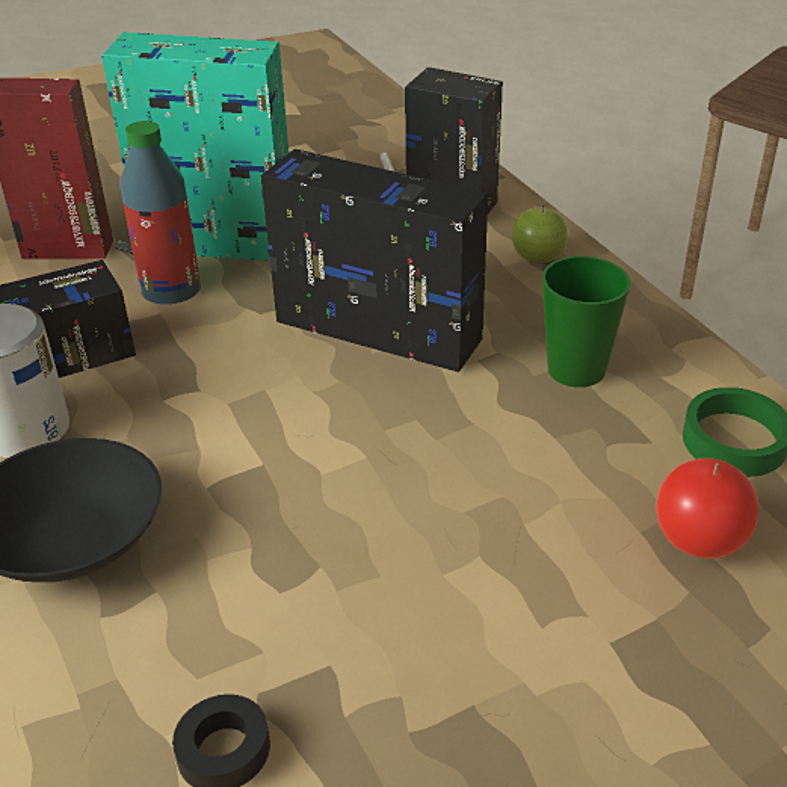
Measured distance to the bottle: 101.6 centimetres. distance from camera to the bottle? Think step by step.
Distance = 101.6 cm (your figure)
No estimate is needed, so the answer is 101.6 cm.
